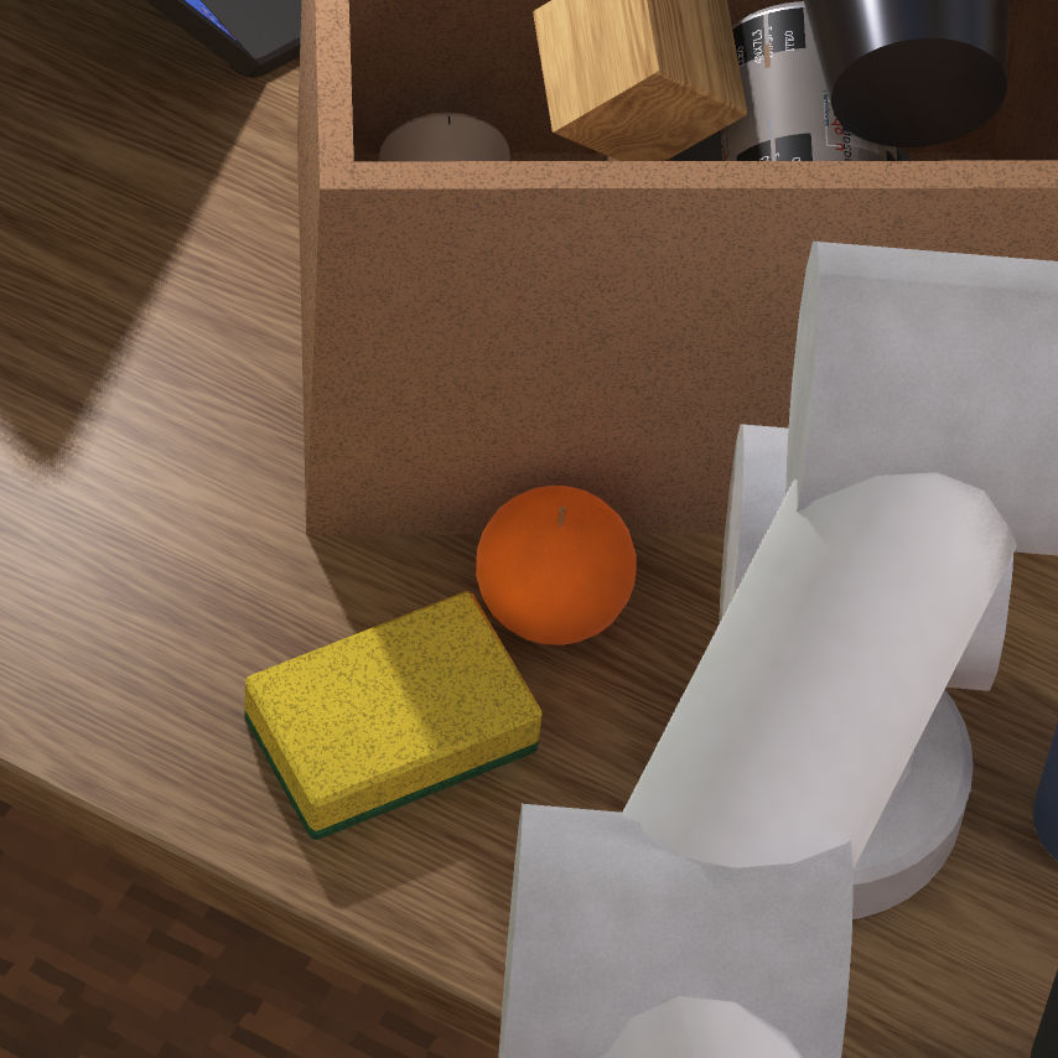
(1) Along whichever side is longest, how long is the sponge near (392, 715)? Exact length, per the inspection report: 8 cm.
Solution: 8 cm
